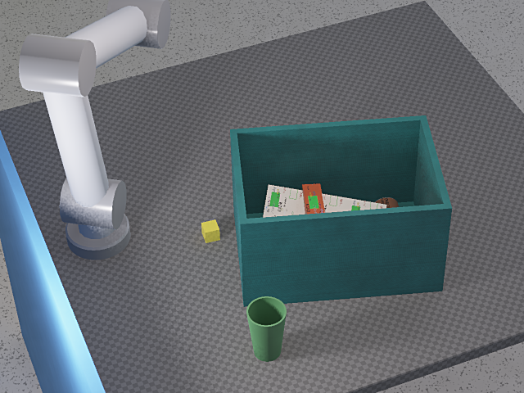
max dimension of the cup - 0.12 m
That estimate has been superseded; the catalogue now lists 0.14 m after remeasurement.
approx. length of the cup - 0.14 m
